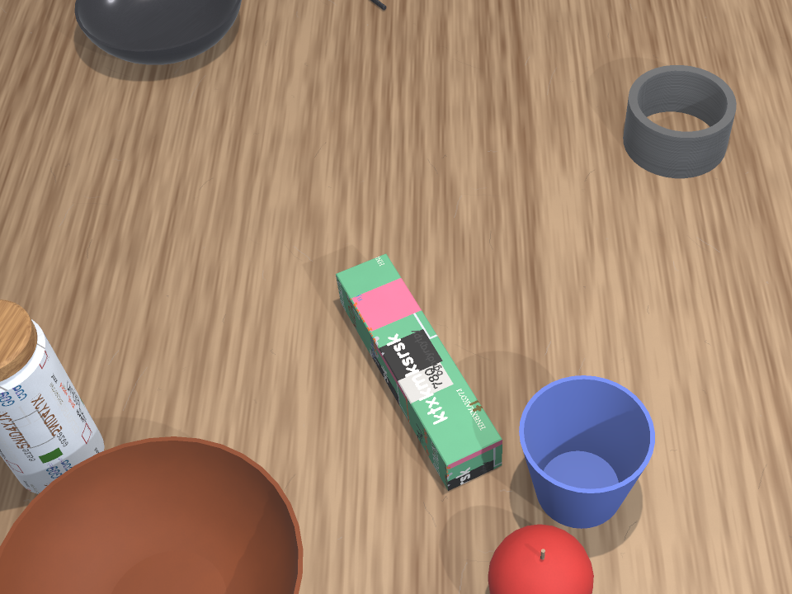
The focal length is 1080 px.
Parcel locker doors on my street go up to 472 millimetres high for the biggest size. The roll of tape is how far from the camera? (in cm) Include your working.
True size ≈ 8.7 cm
Opposite edges: (626, 114), (731, 129)
Apparent size = sqrt((731 - 626)^2 + (129 - 114)^2) = 106 px
Depth = focal length * true size / apparent size = 1080 * 8.7 / 106 = 88.6 cm
